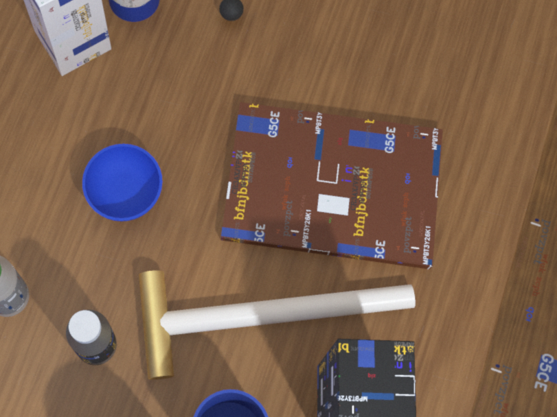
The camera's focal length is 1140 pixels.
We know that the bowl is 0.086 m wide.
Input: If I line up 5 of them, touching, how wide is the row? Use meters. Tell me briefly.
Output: That would be 0.43 m.
